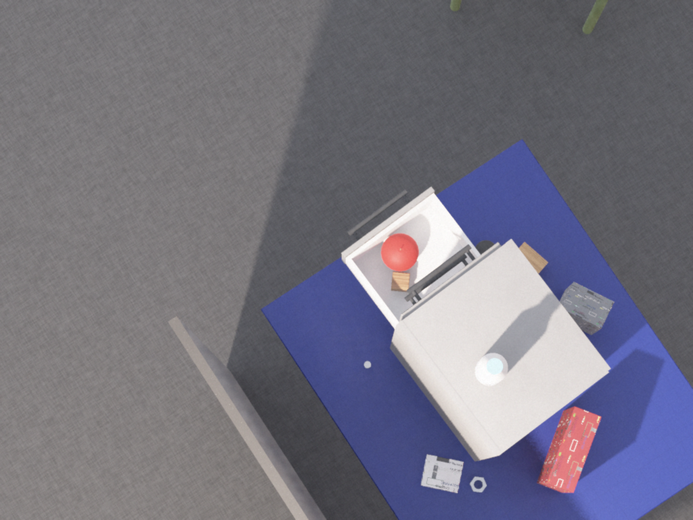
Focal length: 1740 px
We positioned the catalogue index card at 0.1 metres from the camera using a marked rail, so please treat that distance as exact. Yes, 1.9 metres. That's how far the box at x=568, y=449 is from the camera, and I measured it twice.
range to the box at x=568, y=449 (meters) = 1.9
